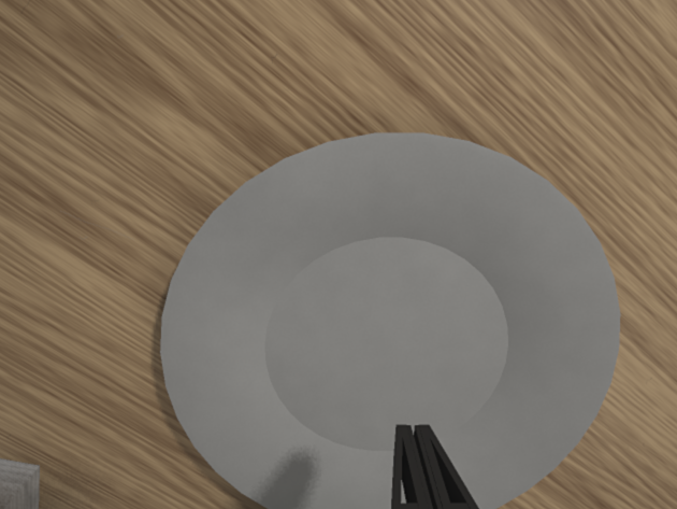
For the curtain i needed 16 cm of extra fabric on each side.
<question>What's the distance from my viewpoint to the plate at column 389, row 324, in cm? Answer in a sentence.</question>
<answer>The range from the camera to the plate at column 389, row 324 is 17 cm.</answer>
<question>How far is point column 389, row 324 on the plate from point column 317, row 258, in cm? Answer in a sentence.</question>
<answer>The 3D distance between point column 389, row 324 on the plate and point column 317, row 258 comes to 4 cm.</answer>
